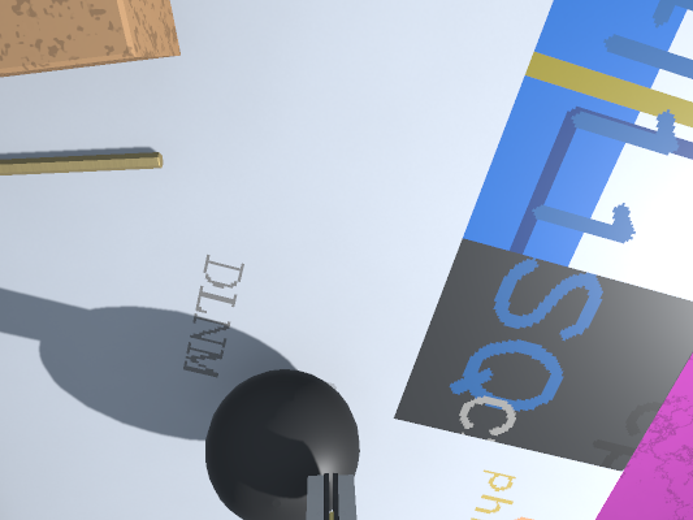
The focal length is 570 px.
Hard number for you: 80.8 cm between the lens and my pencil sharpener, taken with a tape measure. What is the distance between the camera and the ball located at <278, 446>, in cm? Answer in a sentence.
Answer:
The depth of the ball located at <278, 446> is 12.7 cm.
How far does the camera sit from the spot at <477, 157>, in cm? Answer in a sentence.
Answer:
In camera coordinates, the spot at <477, 157> has a depth of 14.2 cm.
